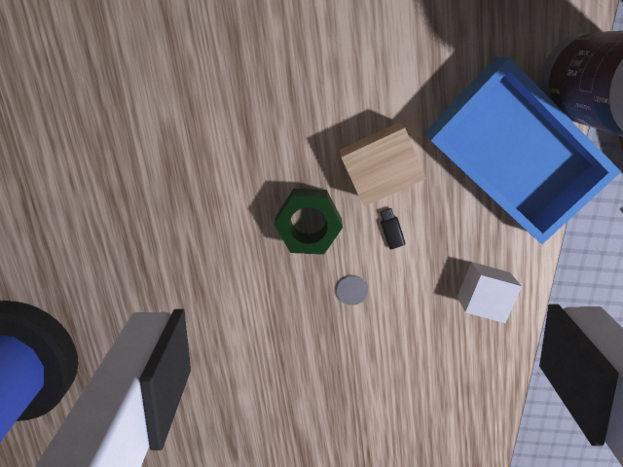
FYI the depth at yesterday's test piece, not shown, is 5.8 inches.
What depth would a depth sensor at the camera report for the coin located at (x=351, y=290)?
15.5 inches

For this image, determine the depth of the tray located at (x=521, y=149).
14.1 inches

